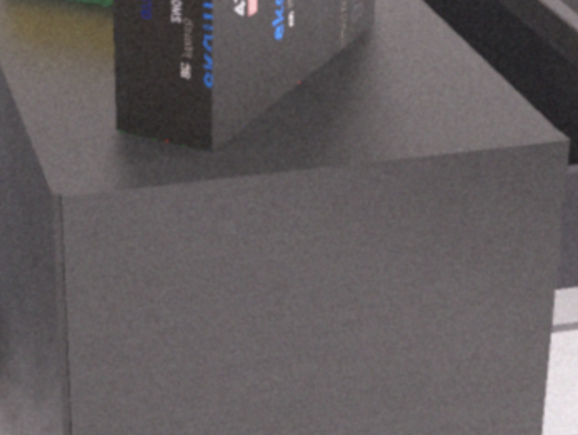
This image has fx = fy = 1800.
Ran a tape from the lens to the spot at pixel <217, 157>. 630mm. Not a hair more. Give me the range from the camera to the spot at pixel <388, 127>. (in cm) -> approx. 65.6 cm
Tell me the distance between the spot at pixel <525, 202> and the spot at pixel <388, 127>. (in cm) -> approx. 5.7 cm
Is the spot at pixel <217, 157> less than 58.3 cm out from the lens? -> no
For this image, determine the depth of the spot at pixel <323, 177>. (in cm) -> approx. 62.5 cm
